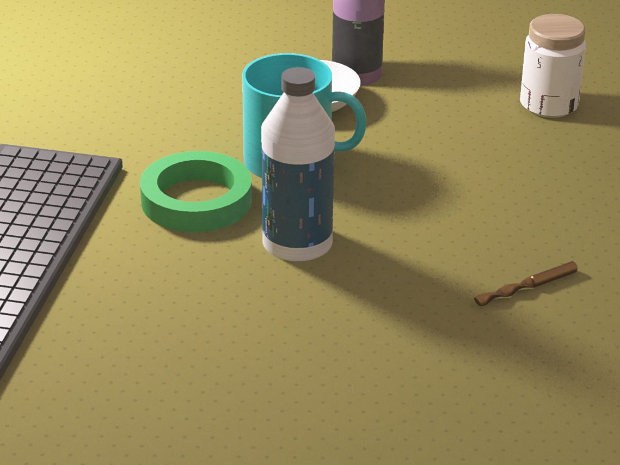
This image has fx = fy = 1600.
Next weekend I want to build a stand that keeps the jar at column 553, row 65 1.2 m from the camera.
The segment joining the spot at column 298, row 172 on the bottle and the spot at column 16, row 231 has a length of 0.28 m.
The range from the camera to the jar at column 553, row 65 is 1.68 m.
